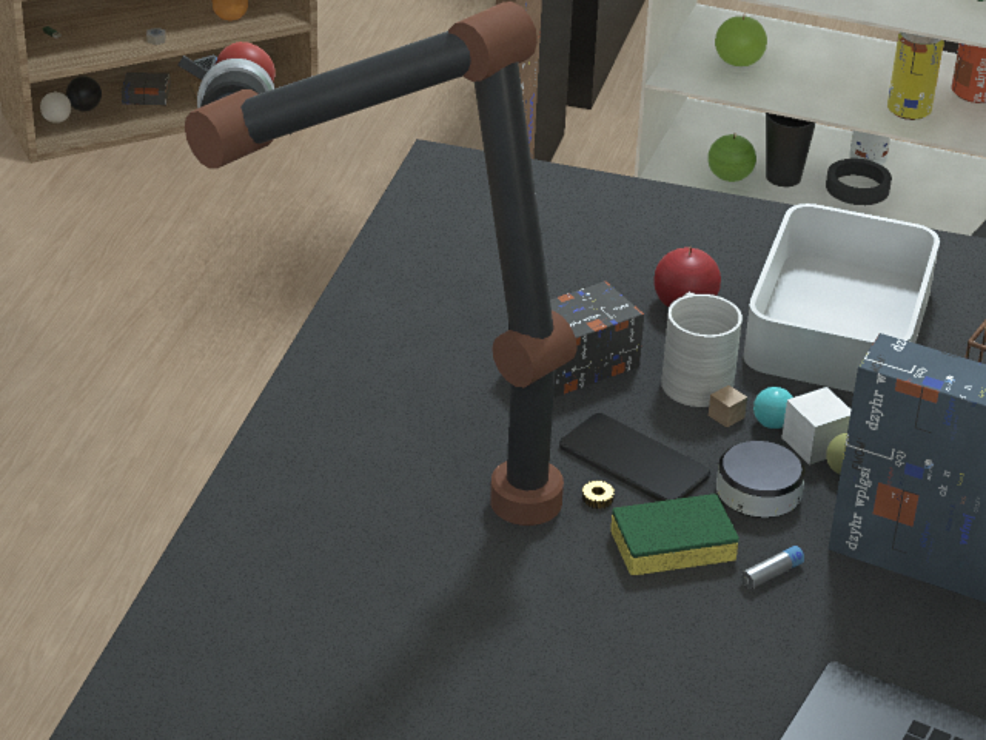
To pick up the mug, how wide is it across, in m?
0.07 m
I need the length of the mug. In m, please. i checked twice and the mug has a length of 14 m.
I think there's been a mix-up: it looks like 0.12 m, not 14 m.
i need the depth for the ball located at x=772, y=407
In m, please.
2.24 m
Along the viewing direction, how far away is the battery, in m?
2.07 m
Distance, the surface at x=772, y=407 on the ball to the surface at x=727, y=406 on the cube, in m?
0.05 m
